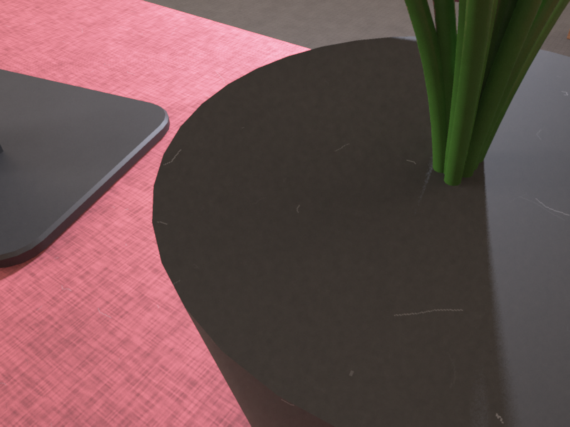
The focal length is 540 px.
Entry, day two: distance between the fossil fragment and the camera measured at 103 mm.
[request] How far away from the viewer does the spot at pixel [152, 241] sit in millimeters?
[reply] roughly 306 mm
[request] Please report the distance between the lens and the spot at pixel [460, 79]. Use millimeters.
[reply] roughly 99 mm
